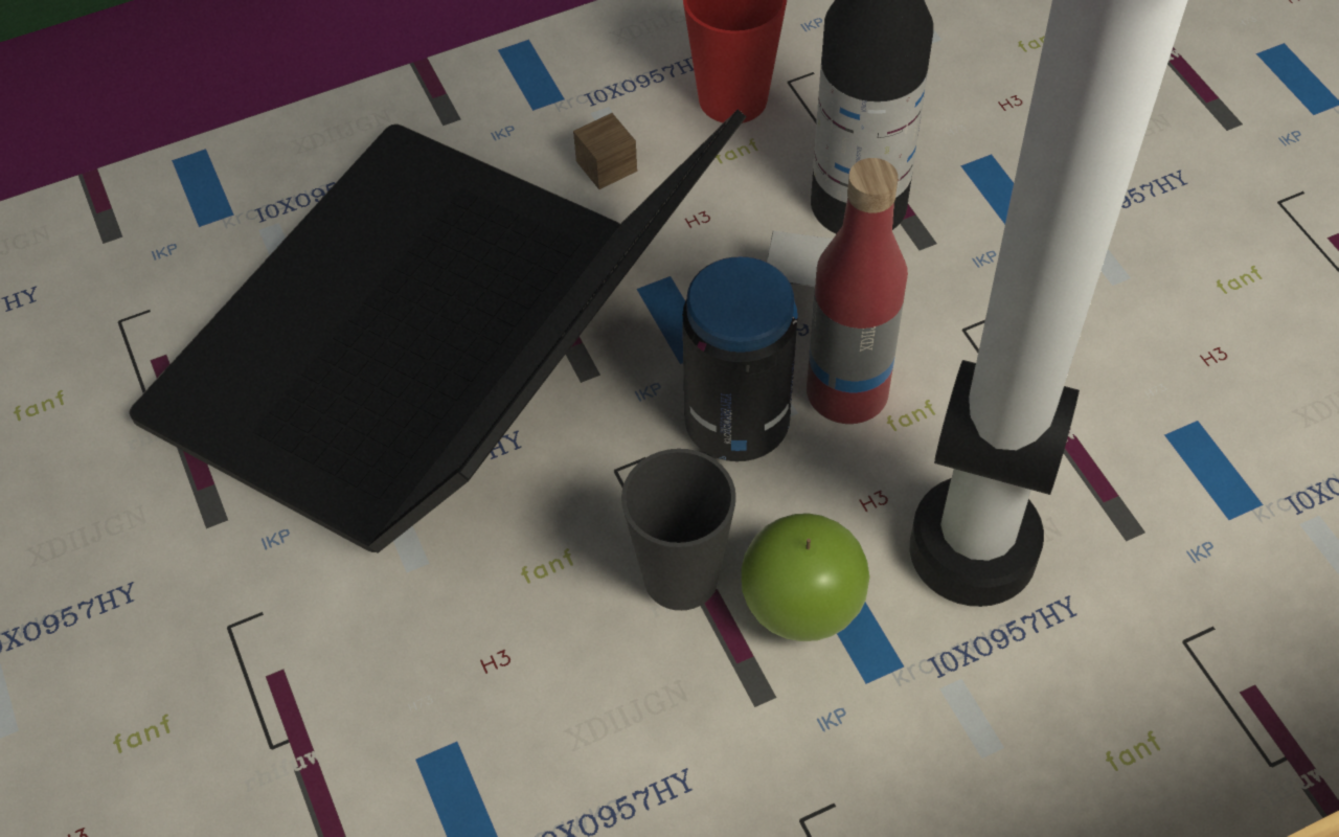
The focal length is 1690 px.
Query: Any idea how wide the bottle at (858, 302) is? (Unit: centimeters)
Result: 5.9 cm
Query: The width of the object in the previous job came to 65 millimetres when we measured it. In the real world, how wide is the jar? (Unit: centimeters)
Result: 7.3 cm
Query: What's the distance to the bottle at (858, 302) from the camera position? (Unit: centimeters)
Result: 109.5 cm
